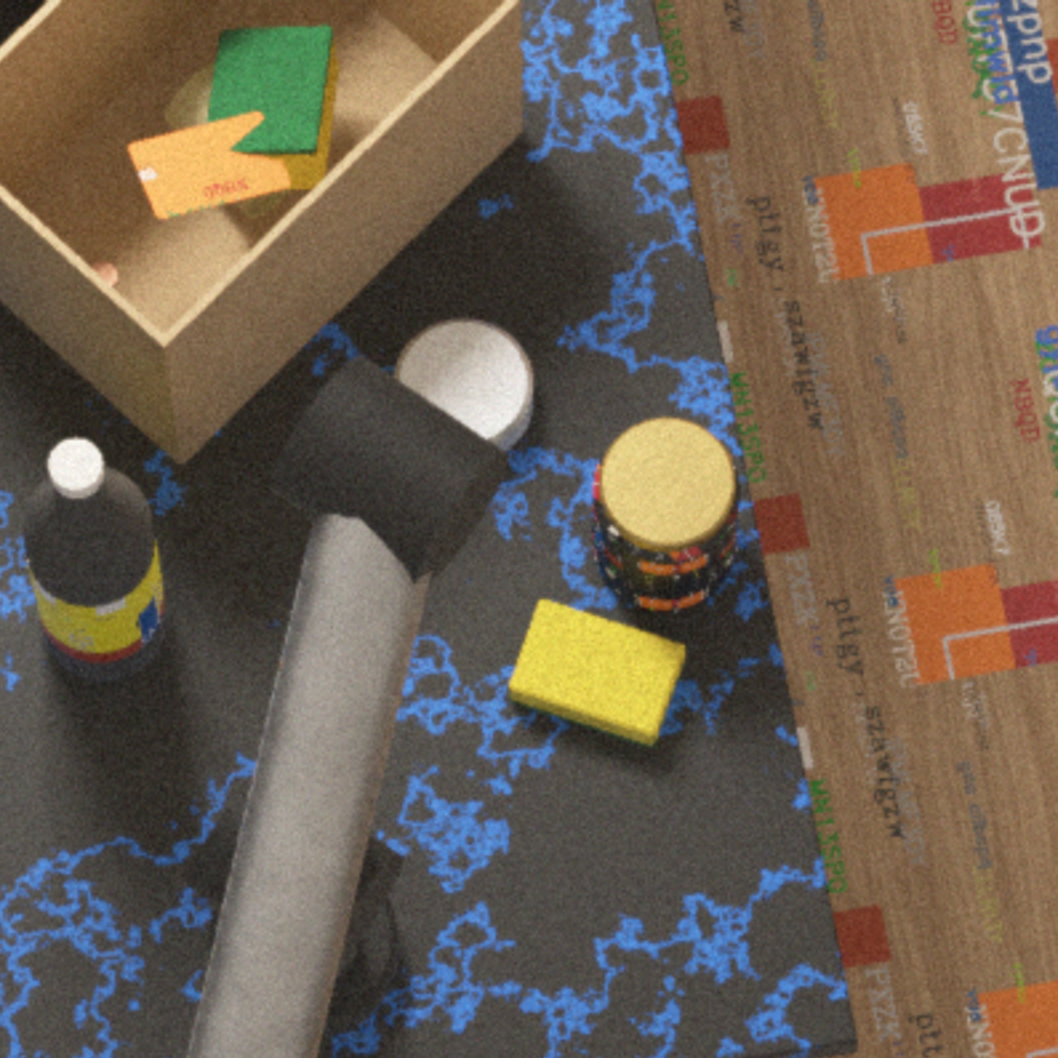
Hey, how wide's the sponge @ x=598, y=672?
Around 0.2 feet
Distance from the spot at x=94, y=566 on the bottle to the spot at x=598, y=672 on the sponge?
Around 1.1 feet
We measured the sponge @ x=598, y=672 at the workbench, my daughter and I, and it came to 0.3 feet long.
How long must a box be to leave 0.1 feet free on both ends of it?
0.5 feet
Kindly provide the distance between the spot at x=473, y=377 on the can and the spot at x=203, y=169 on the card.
Around 0.7 feet
